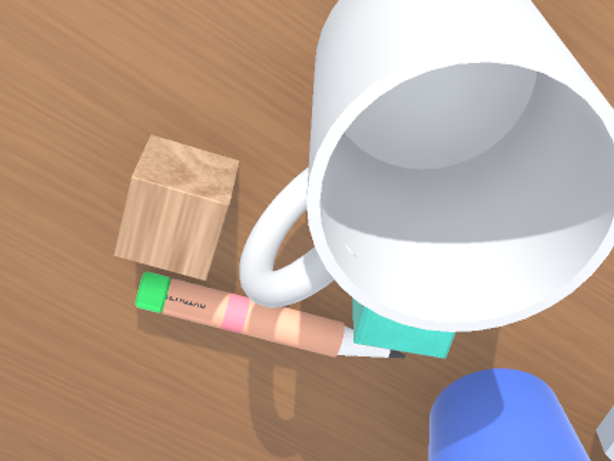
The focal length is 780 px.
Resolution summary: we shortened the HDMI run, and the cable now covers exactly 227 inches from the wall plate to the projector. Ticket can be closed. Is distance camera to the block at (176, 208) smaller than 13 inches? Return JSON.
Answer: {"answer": true}
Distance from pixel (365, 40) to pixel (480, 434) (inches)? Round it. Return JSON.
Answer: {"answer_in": 6}
